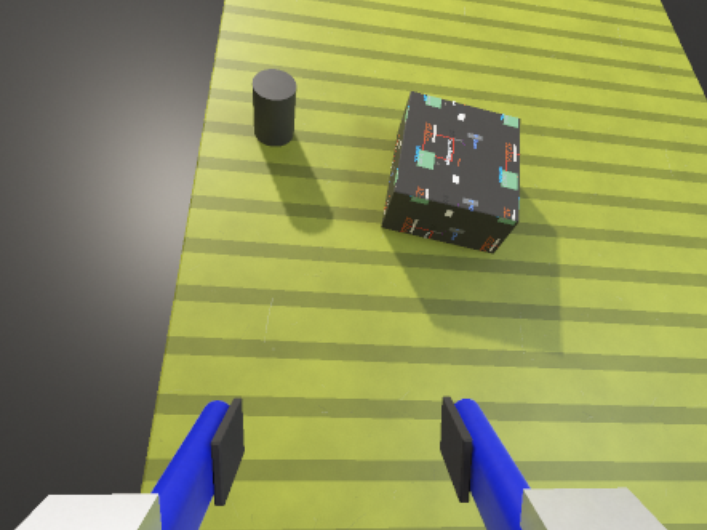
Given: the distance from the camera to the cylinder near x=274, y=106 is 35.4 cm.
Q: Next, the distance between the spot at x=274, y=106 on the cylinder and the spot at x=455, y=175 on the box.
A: 13.8 cm.
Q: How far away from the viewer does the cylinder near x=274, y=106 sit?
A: 35.4 cm.
